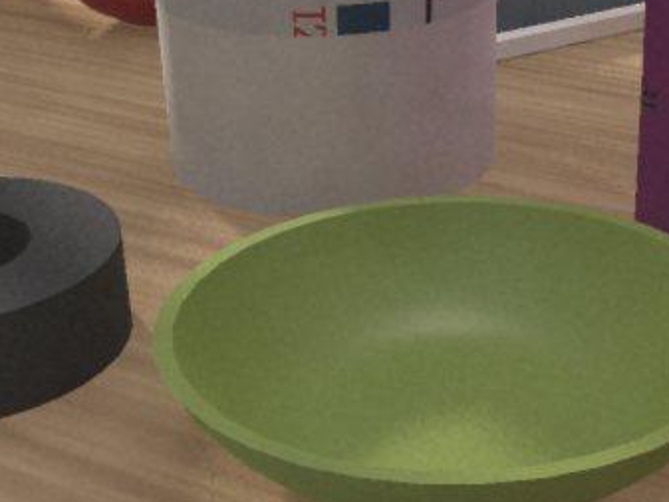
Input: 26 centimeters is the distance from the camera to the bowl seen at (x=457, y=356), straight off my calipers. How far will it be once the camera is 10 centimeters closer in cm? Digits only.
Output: 16
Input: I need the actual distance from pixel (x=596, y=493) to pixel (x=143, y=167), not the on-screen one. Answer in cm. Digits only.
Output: 18
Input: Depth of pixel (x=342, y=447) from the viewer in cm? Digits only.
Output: 23.6
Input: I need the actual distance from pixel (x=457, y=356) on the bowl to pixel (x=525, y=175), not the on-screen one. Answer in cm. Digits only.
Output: 9.2
